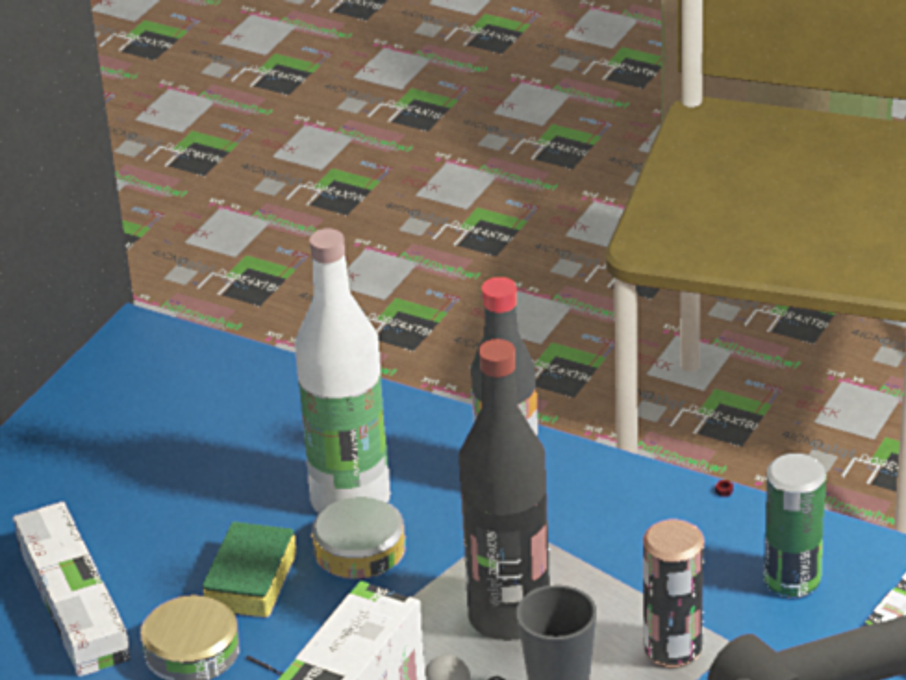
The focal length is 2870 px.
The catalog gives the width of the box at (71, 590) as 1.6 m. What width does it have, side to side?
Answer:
That 1.6 m doesn't fit this picture. I'd estimate 0.05 m.
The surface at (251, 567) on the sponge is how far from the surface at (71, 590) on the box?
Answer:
0.16 m.
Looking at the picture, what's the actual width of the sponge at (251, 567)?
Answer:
0.07 m.
